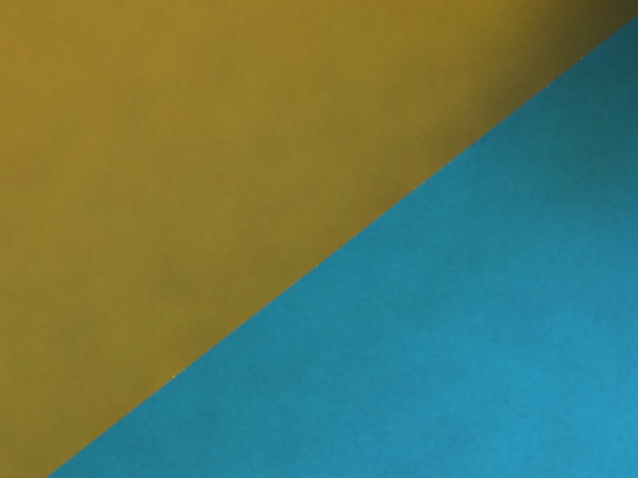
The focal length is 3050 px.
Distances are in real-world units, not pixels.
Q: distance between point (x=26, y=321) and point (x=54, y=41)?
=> 3.9 centimetres.
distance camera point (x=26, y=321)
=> 38 centimetres.
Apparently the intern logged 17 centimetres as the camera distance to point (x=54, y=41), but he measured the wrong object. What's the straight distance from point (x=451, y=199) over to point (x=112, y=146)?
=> 7.6 centimetres.
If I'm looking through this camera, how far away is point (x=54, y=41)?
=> 36.1 centimetres.
